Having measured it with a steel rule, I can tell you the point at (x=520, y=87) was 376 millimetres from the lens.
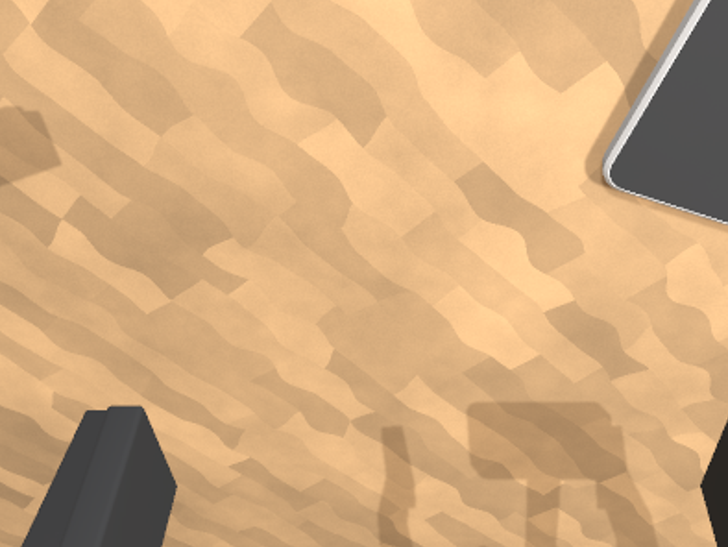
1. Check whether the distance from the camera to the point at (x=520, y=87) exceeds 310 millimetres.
Yep
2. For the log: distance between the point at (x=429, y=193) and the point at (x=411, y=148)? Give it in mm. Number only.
28
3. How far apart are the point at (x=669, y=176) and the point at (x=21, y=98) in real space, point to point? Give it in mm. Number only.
322
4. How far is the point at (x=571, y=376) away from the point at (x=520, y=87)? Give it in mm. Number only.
207
